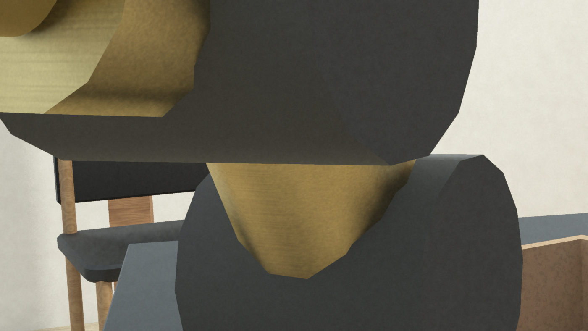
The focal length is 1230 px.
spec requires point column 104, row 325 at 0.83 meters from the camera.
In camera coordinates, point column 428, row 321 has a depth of 0.453 meters.
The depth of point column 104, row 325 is 1.078 meters.
